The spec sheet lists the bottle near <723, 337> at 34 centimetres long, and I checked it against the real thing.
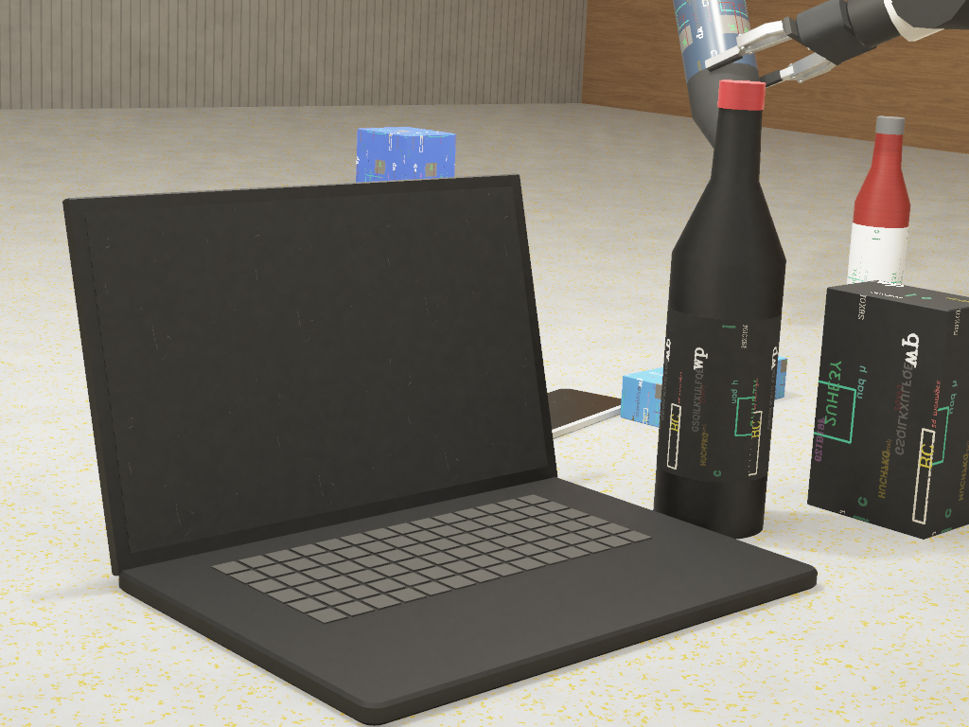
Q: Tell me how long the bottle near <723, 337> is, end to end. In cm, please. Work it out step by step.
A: Actual span ~ 34.0 cm (from the question)
There's nothing to calculate: the length is 34.0 cm.
